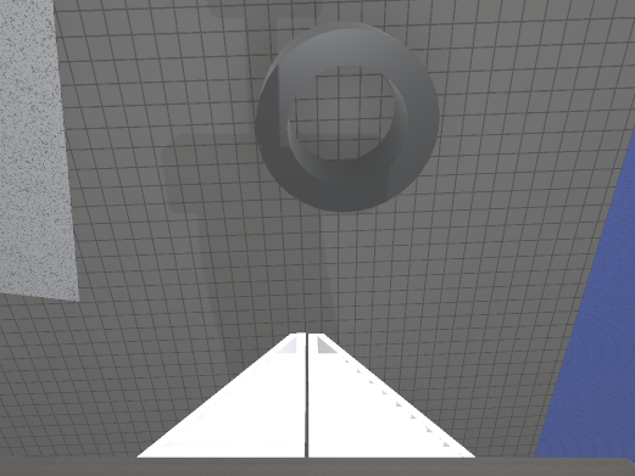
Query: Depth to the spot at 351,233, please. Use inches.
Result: approx. 15.8 inches
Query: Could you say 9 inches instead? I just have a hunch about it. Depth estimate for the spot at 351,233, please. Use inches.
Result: approx. 15.8 inches
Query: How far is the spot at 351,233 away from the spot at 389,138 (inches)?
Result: approx. 3.4 inches
